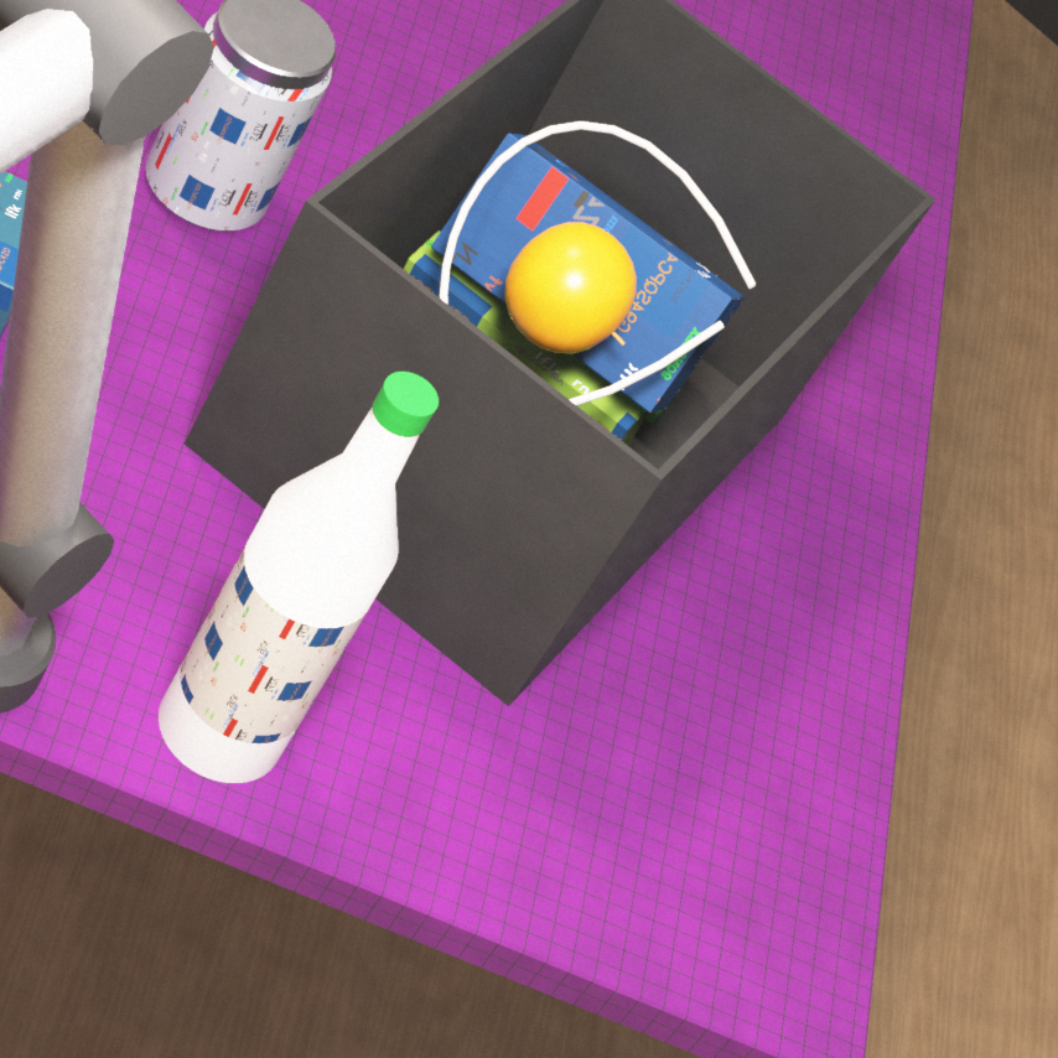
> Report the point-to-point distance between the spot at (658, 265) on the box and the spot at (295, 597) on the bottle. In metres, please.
approximately 0.39 m
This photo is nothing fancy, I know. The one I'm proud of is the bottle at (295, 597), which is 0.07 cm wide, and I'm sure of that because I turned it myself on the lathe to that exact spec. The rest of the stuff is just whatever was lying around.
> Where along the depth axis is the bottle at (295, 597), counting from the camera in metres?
approximately 1.72 m
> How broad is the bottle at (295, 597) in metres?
It looks closer to 0.07 m, so I'd double-check that 0.07 cm.
